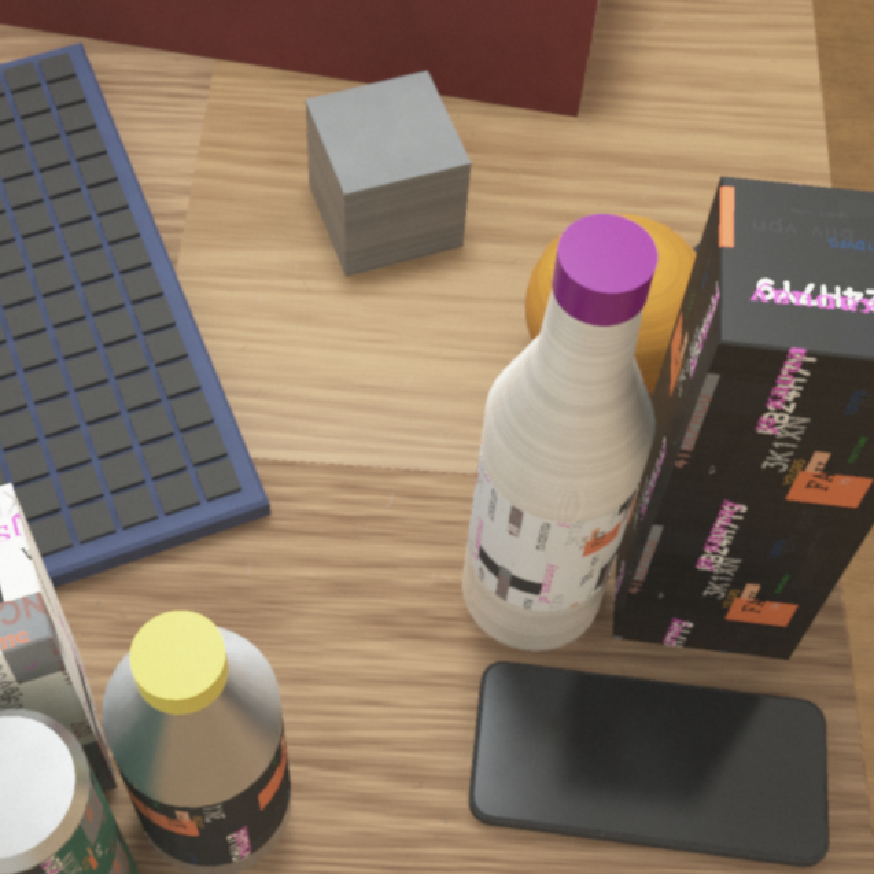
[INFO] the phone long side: 140 mm.
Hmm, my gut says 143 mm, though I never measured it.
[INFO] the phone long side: 140 mm.
